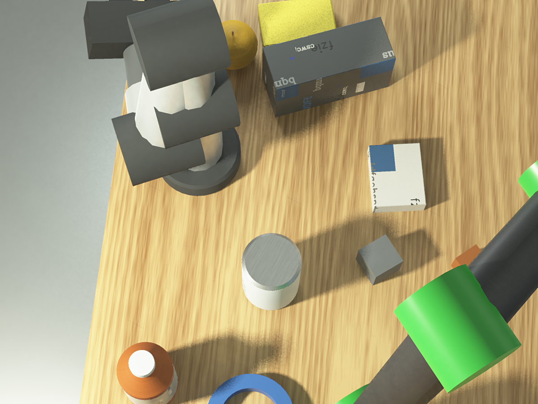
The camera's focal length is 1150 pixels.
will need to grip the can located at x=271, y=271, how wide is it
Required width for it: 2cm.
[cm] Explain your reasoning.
Depth ≈ 141.2 cm
Edge pixels: (242, 271), (300, 271)
Apparent size = 300 - 242 = 58 px
Real size = depth · apparent size / focal length = 141.2 · 58 / 1150 = 7.1 cm
